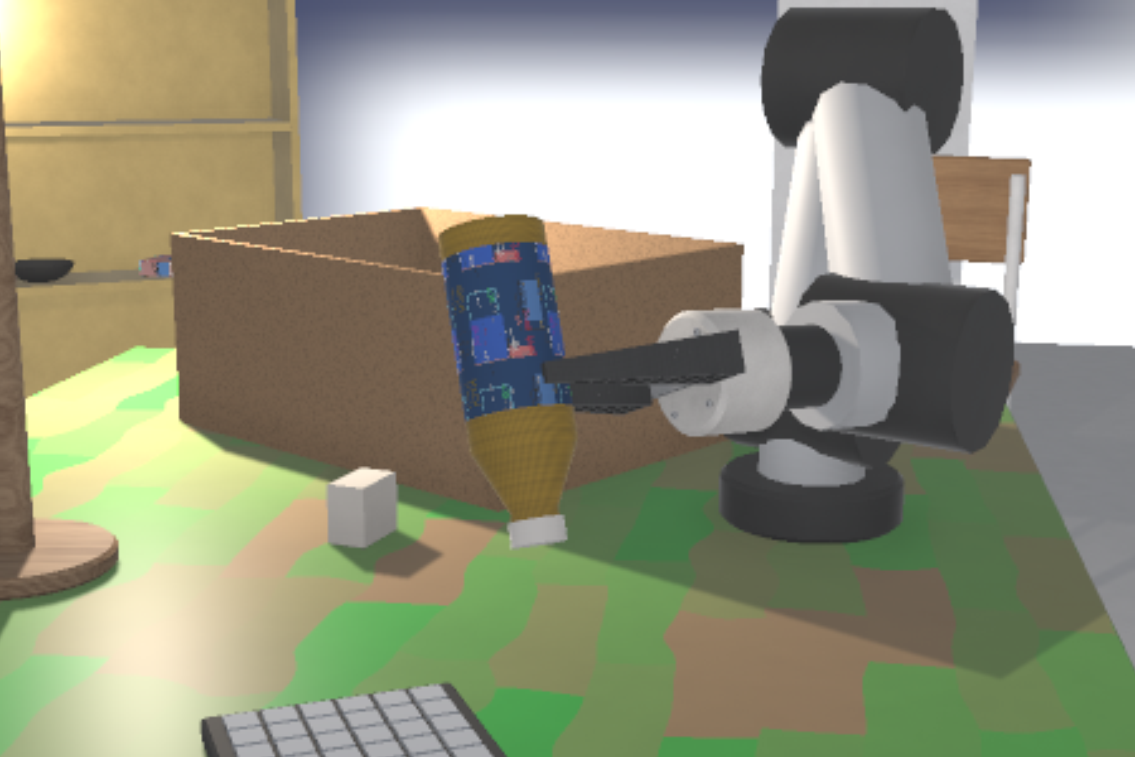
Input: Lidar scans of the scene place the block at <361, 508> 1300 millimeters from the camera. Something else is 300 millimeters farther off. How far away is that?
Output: 1600 millimeters
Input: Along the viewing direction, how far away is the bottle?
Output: roughly 991 millimeters
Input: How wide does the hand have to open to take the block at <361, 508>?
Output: roughly 56 millimeters
